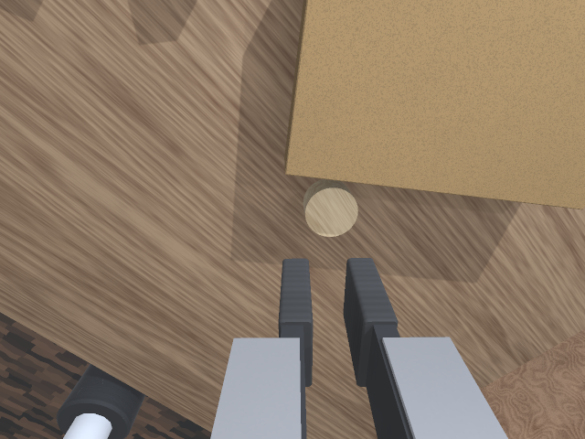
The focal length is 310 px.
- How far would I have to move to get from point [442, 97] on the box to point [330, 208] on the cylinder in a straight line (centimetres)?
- Approximately 11.9 cm.
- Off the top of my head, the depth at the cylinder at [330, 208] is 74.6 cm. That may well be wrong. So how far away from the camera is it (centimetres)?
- I'd estimate 27.6 cm.
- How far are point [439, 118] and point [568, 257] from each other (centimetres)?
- Roughly 25.6 cm.
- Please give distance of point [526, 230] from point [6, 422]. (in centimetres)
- It's about 261.7 cm.
